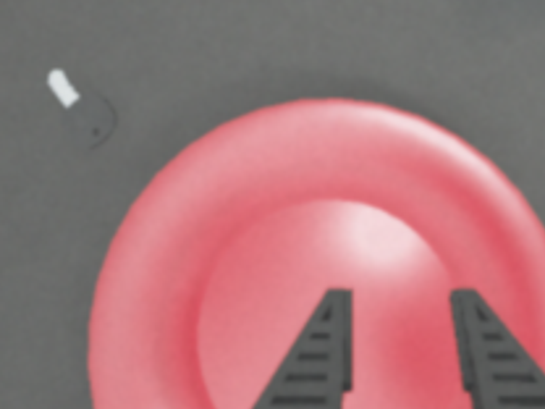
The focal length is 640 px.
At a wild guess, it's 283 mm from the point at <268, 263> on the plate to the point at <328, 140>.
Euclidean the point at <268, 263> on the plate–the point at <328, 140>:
64 mm.
